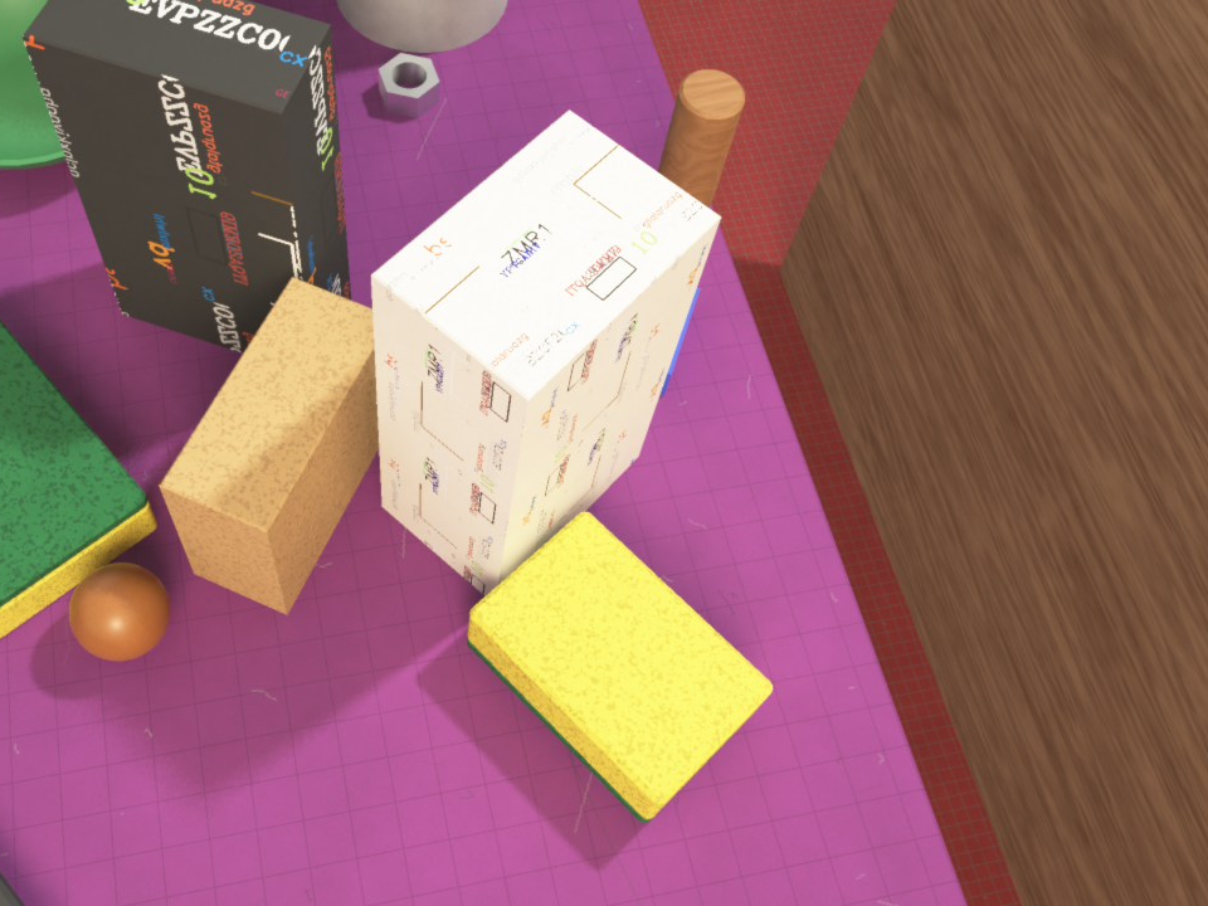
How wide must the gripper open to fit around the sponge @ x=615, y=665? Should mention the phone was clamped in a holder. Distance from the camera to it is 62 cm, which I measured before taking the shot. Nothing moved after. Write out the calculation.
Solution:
Depth = 62.0 cm (your figure)
Opposite edges: (548, 727), (676, 595)
Size in the image = sqrt((676 - 548)^2 + (727 - 595)^2) = 184 px
Focal length ≈ 1260 px
True size = depth * size in the image / focal length = 62.0 * 184 / 1260 = 9.1 cm
